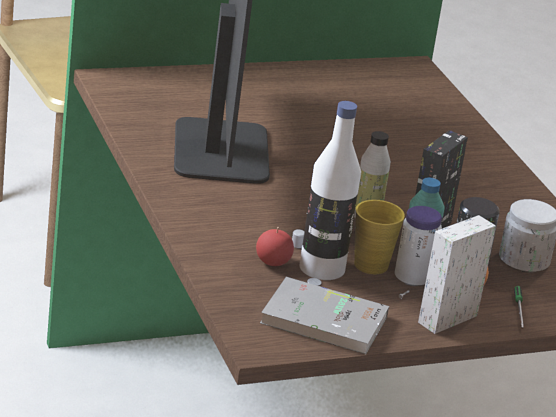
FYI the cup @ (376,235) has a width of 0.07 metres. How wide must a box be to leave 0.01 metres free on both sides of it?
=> 0.09 metres
